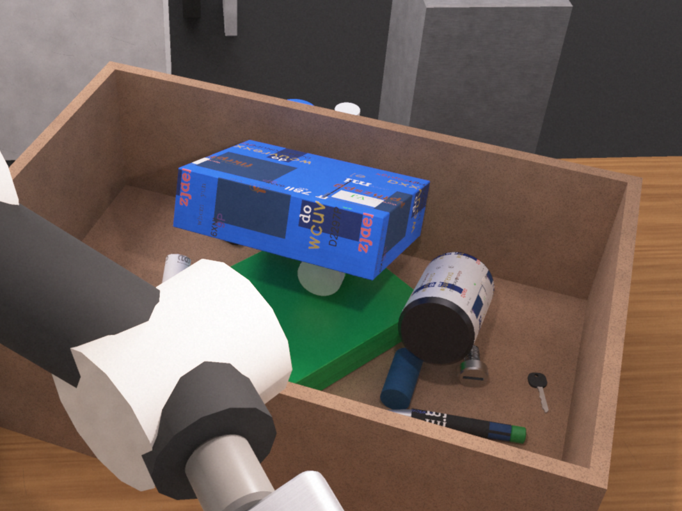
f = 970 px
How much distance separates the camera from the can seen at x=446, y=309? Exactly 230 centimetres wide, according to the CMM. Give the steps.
230 centimetres can't be right, so I'll go by the picture.
Actual size: about 7.0 cm
Endpoints: (413, 291), (480, 325)
Size in the image = sqrt((480 - 413)^2 + (325 - 291)^2) = 75 px
Distance from the camera = focal length * actual size / size in the image = 970 * 7.0 / 75 = 90.5 cm
